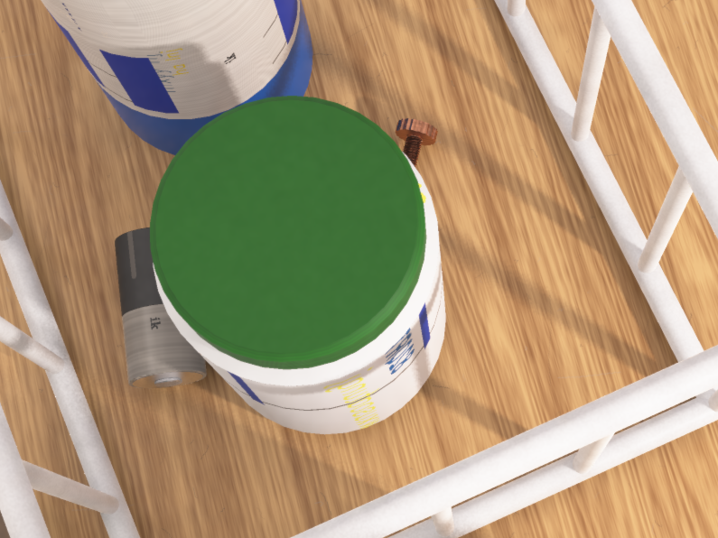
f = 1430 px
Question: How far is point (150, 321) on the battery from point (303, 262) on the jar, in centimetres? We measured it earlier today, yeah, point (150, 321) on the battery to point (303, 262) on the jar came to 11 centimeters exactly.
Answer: 11

